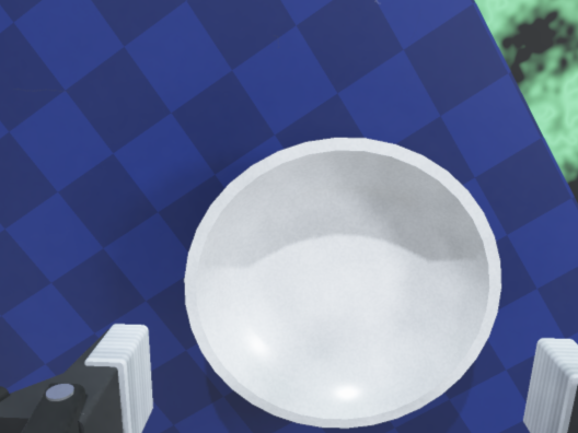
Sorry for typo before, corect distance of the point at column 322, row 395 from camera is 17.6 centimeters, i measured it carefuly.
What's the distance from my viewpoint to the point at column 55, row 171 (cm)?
Approximately 17.1 cm.
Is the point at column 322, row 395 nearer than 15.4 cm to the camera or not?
No.
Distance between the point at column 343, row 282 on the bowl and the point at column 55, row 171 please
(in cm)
Approximately 10.3 cm.
